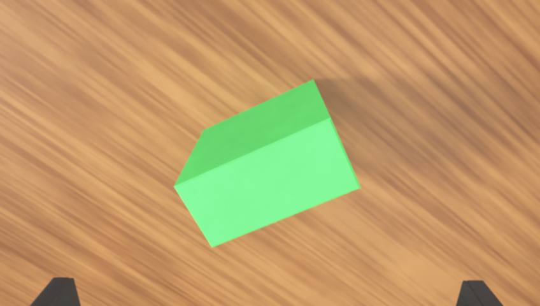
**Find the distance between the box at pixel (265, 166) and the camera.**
166mm

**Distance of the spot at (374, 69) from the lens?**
229mm

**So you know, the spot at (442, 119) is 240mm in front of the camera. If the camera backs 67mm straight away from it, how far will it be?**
307mm

